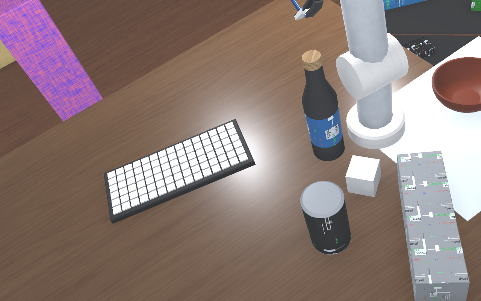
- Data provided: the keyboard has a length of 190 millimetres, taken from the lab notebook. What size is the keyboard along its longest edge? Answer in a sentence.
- It's 190 millimetres long.
